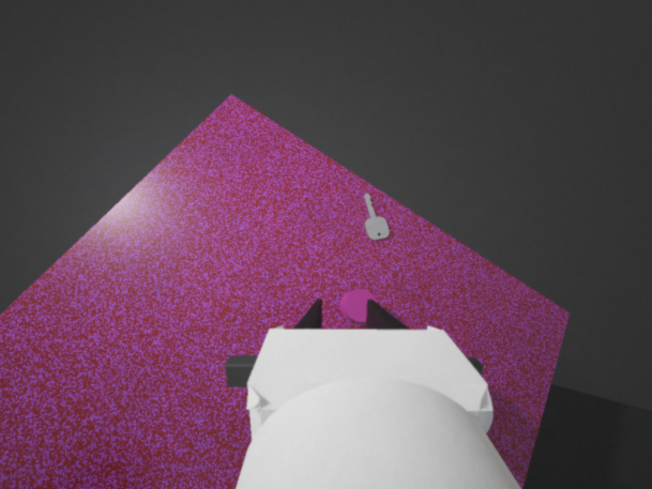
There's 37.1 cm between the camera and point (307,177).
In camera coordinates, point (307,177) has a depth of 37.1 cm.
